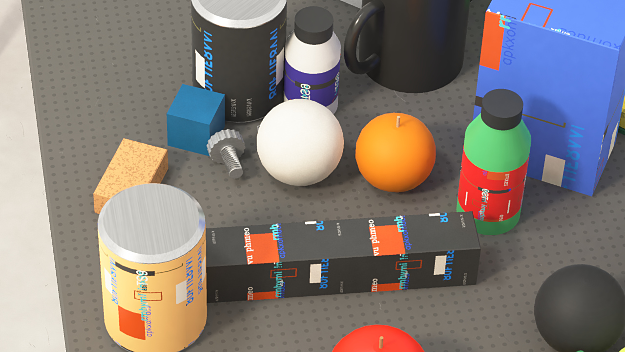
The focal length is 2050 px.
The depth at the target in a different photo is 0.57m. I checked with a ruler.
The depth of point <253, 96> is 1.61m.
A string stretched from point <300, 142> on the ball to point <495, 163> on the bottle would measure 0.15m.
